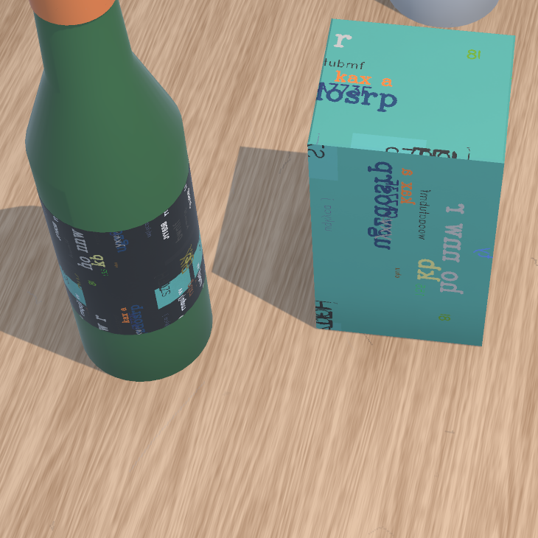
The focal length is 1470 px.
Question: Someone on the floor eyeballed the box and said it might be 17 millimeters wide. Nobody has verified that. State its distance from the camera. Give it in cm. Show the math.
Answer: True span ≈ 7.5 cm
Edges: (309, 173), (500, 191)
Span in the image = √((500 − 309)² + (191 − 173)²) = 192 px
Distance = focal length × true span / span in the image = 1470 × 7.5 / 192 = 57.4 cm
